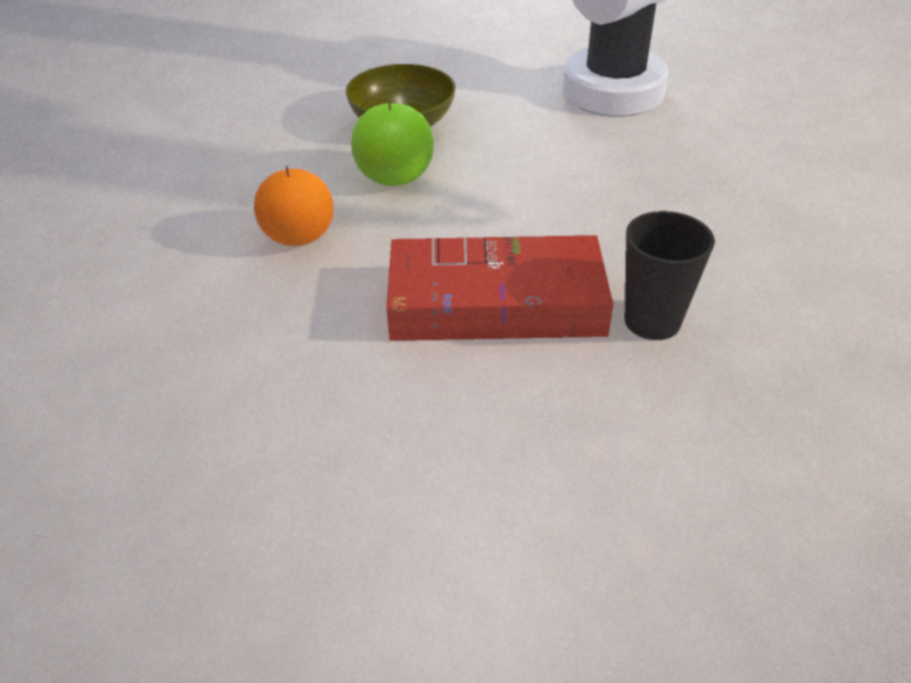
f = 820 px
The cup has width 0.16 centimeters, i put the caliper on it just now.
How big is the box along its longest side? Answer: about 17.8 centimeters
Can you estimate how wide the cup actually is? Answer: 0.16 centimeters can't be right. It looks like about 5.7 centimeters.
